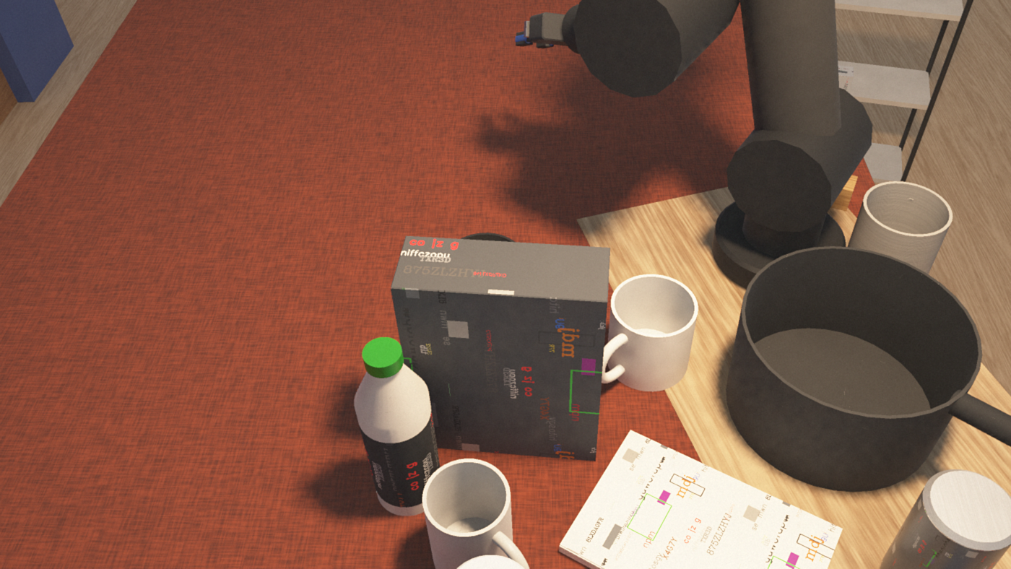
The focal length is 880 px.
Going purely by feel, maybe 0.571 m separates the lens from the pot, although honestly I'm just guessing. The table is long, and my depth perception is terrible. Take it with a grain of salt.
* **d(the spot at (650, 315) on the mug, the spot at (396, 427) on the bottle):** 0.33 m
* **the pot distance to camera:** 0.876 m
